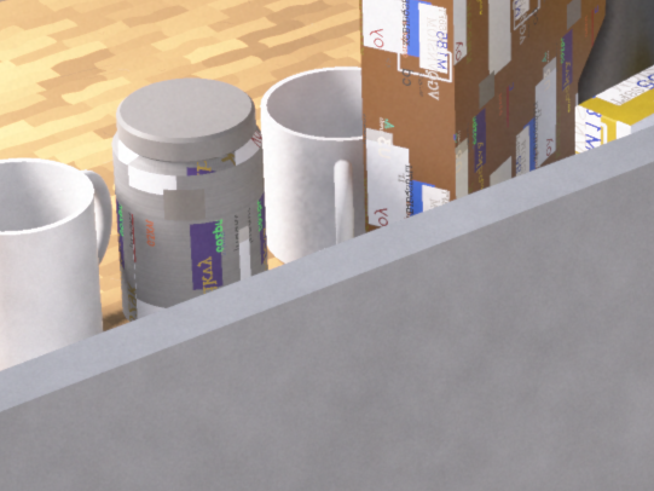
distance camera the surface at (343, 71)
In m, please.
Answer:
2.08
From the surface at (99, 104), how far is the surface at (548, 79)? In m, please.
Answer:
0.34
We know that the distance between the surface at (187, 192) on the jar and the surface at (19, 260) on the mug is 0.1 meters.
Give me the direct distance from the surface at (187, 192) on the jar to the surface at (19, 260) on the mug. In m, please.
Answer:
0.1
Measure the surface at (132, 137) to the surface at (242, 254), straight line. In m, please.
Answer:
0.09
